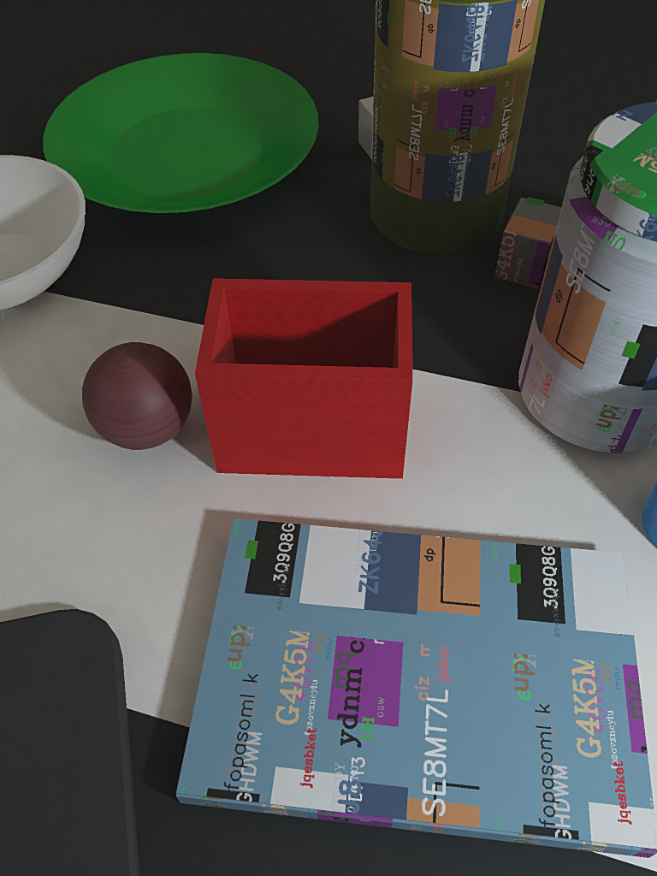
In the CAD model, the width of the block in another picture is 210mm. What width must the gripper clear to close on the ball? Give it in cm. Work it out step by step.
Distance from the camera ≈ 40.4 cm
Edges: (82, 396), (192, 396)
Span in the image = 192 - 82 = 110 px
Focal length ≈ 820 px
Real span = distance from the camera · span in the image / focal length = 40.4 · 110 / 820 = 5.4 cm
